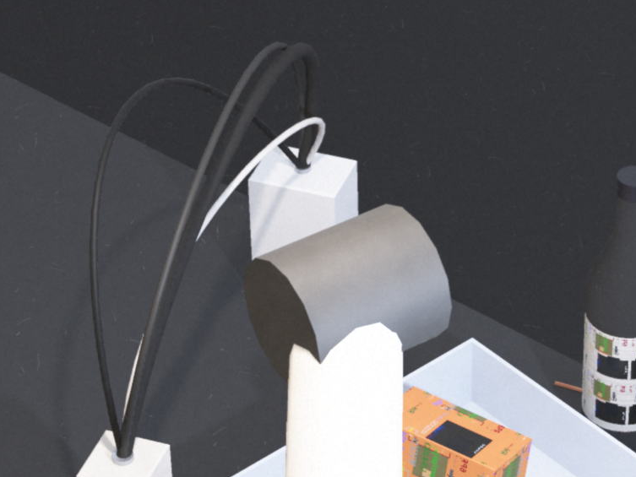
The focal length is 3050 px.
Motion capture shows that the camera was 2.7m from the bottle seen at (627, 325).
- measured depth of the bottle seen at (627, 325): 2.7m.
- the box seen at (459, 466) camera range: 2.6m.
